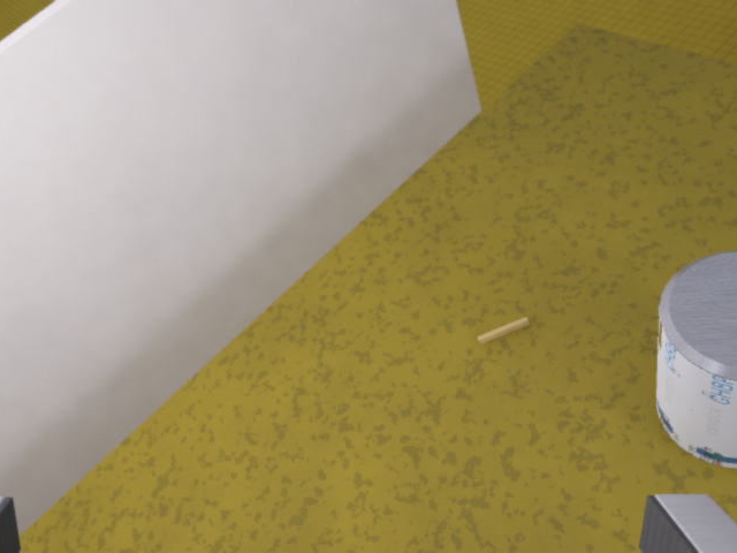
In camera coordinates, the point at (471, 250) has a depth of 53 cm.
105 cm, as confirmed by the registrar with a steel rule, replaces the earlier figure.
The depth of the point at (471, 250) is 105 cm.
